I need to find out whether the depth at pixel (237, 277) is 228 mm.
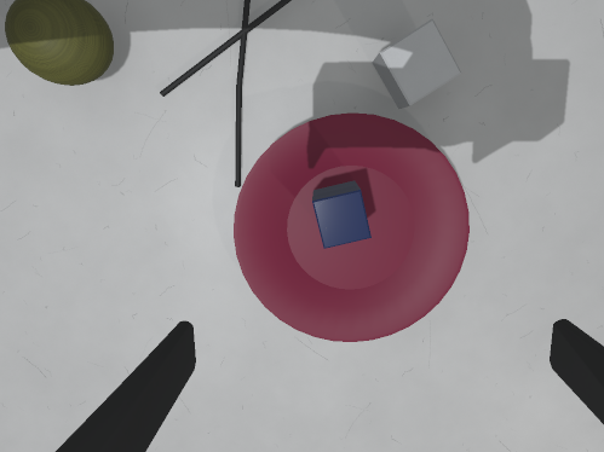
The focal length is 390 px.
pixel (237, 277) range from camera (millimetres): 317
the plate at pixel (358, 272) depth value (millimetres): 307
